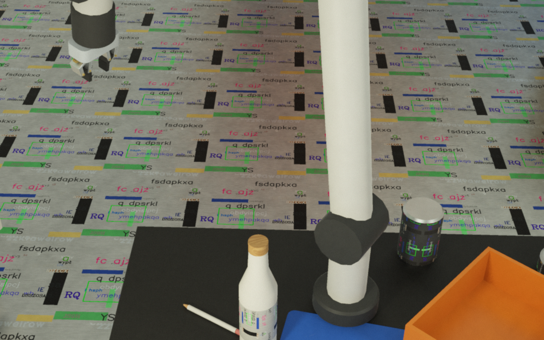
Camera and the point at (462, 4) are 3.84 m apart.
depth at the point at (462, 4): 3.84 m
